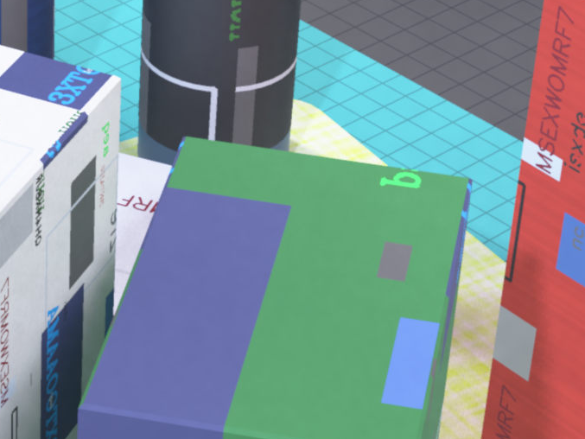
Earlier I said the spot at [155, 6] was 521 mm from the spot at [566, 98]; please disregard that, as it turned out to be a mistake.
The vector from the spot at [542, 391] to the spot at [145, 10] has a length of 219 mm.
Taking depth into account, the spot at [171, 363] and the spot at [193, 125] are 353 mm apart.
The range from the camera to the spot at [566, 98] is 613 mm.
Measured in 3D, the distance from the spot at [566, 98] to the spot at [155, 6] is 219 mm.
